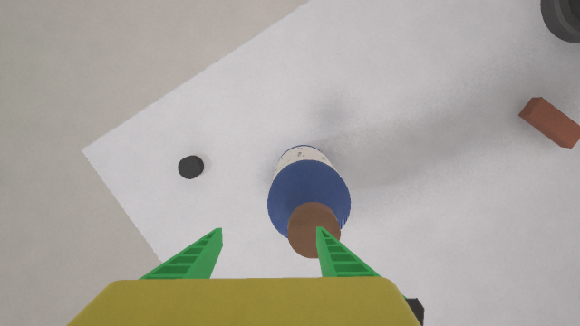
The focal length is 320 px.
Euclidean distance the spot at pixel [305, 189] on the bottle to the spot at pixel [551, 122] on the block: 30 cm
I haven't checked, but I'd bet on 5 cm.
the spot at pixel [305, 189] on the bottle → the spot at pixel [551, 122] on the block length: 30 cm
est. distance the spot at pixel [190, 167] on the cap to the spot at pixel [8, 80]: 141 cm
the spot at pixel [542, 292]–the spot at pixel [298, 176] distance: 37 cm
